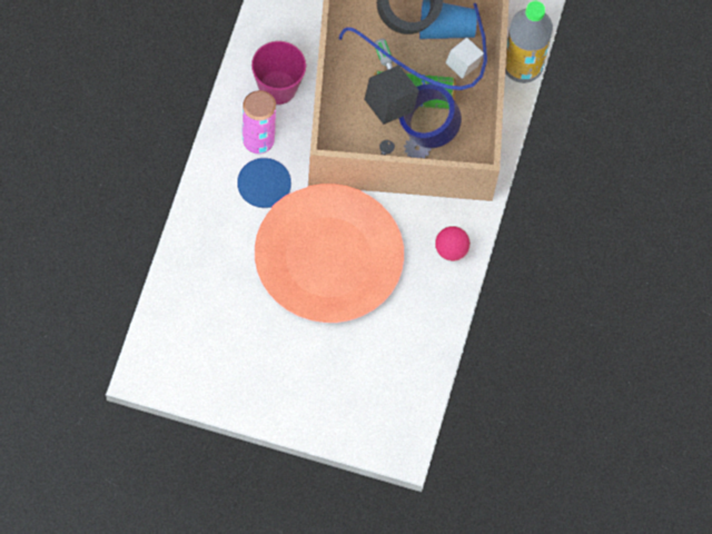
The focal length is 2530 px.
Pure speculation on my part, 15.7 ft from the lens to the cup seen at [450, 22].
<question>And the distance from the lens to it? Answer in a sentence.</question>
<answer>Its depth is about 13.6 ft.</answer>
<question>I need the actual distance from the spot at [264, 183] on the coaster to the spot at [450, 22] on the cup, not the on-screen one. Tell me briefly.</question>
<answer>Roughly 1.3 ft in a straight line.</answer>
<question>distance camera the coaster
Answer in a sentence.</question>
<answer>It's about 13.4 ft away.</answer>
